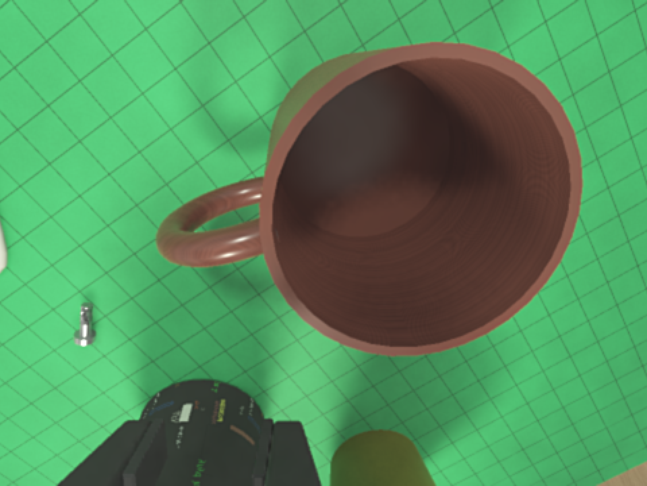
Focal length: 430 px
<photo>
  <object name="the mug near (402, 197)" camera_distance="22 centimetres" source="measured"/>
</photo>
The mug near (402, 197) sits 22 centimetres from the camera.
